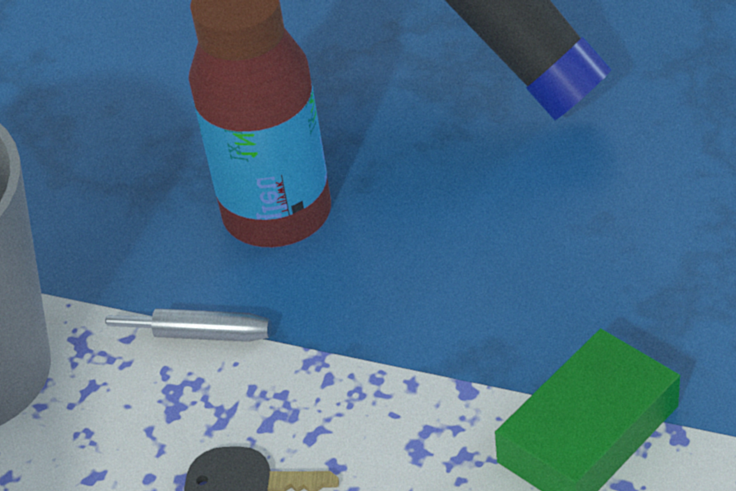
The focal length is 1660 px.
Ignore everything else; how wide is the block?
Approximately 3.8 cm
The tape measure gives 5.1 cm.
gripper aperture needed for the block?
5.1 cm
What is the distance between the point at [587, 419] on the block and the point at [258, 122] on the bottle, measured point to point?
Approximately 21.2 cm
